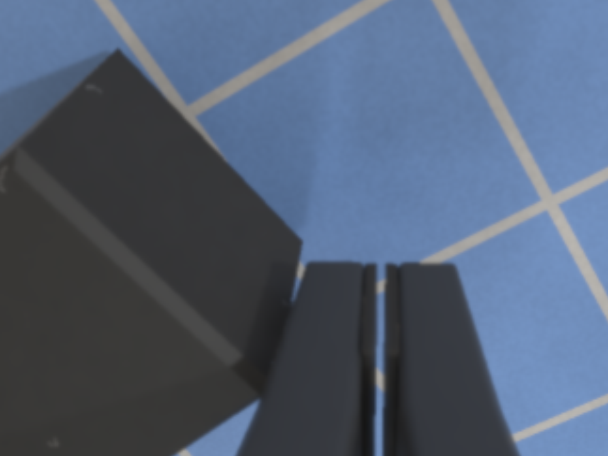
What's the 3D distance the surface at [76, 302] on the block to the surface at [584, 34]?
6.1 centimeters

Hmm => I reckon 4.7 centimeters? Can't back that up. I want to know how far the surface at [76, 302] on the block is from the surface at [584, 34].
6.1 centimeters

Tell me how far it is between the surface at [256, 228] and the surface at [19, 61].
3.3 centimeters

